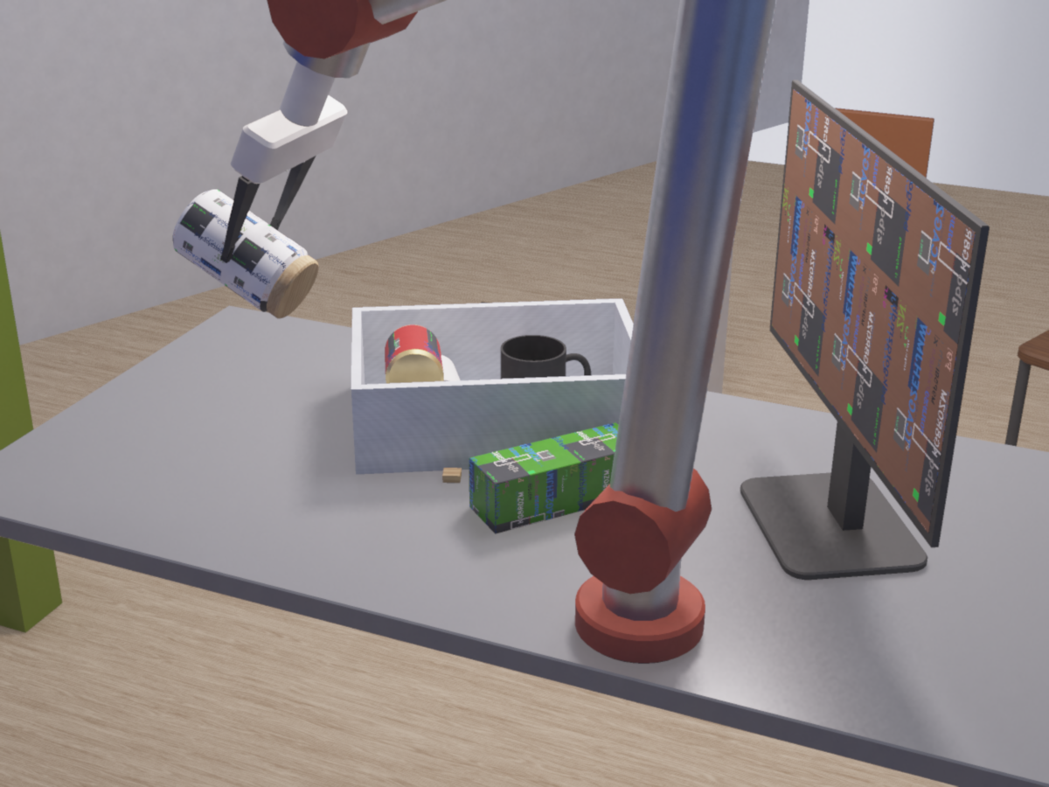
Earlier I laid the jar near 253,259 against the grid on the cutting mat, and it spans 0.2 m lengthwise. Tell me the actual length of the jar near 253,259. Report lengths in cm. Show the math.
Actual span = 20.0 cm (your figure)
Answer: 20.0 cm
